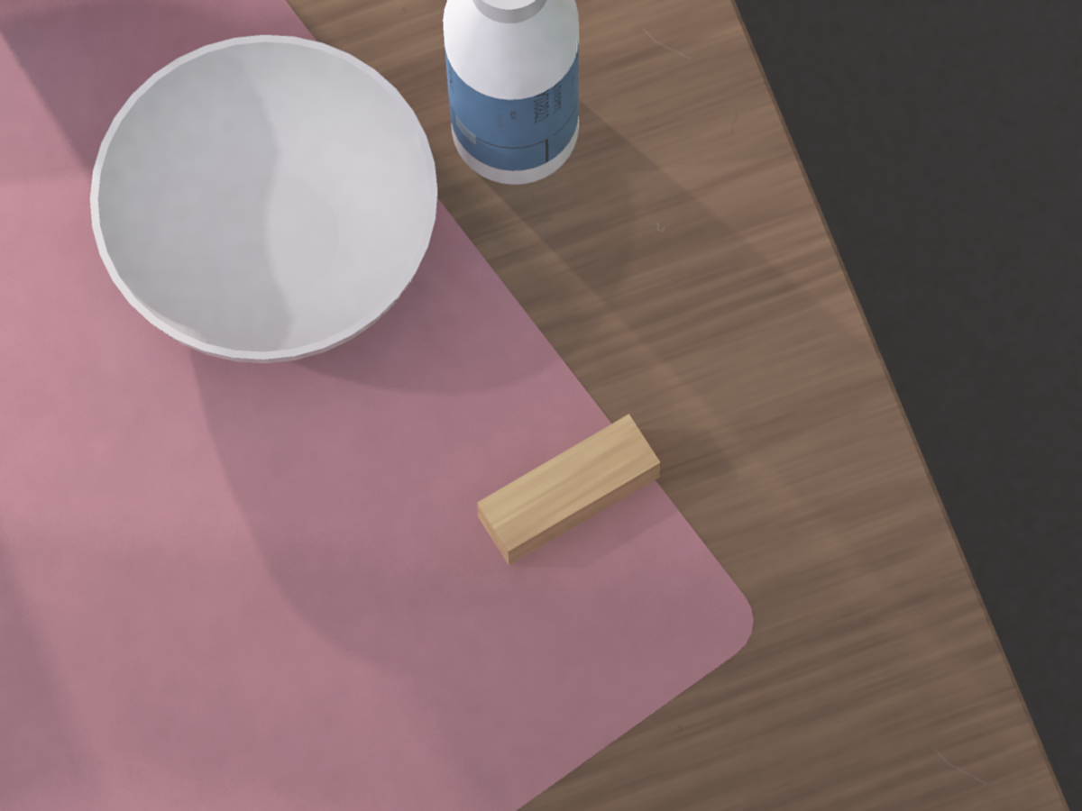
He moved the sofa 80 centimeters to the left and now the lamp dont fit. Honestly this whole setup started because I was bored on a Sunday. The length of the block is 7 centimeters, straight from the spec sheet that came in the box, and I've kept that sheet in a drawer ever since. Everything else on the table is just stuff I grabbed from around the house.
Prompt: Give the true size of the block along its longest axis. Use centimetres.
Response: 7 centimeters

